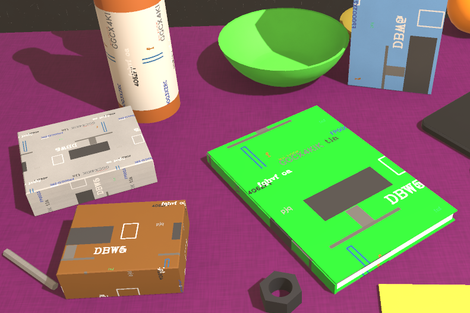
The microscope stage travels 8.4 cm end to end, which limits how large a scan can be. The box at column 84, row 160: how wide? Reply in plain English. My estimate is 10 cm.
